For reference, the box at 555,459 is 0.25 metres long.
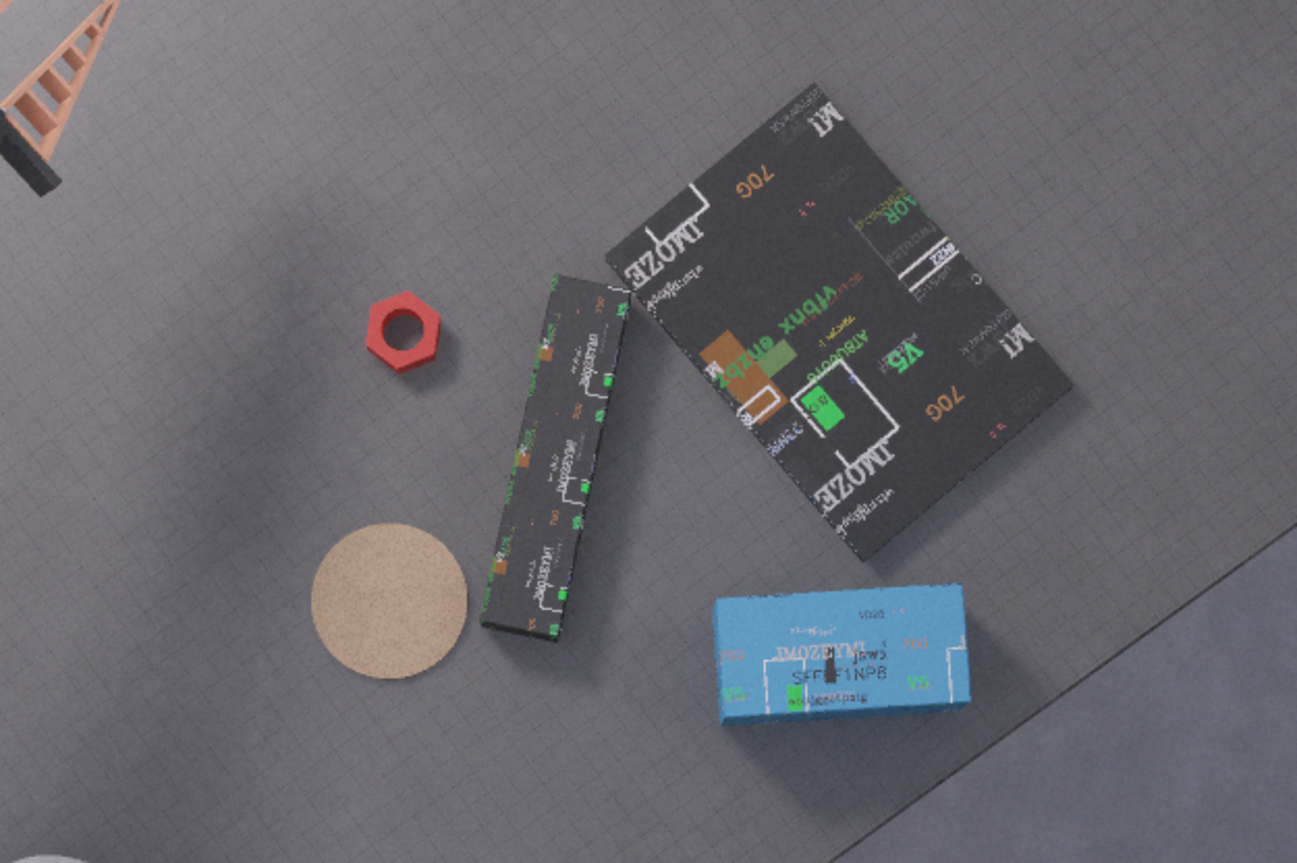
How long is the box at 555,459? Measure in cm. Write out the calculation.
Actual size = 25.0 cm (given)
There's nothing to calculate: the length is 25.0 cm.
